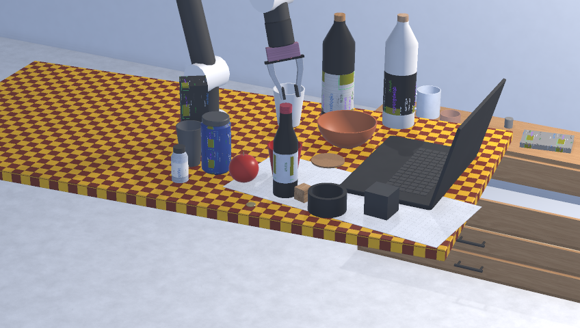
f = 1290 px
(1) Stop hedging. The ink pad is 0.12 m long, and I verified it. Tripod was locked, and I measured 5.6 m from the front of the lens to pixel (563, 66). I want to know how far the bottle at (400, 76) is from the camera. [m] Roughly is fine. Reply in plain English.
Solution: That's 3.5 m.
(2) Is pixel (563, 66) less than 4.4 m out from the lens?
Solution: No
